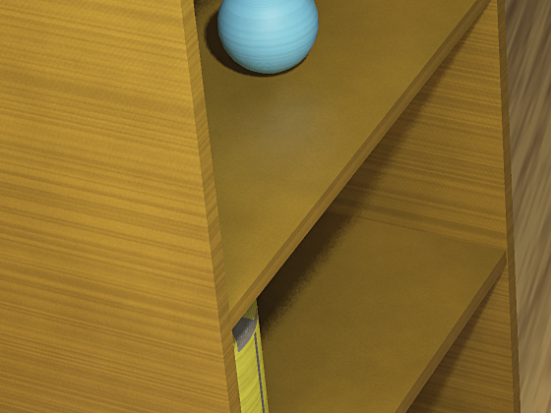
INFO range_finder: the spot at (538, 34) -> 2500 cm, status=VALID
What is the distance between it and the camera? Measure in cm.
2500 cm can't be right. It looks like about 162.6 cm.
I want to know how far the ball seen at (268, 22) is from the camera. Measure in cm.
105.2 cm
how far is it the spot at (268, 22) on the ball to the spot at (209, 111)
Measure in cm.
4.2 cm
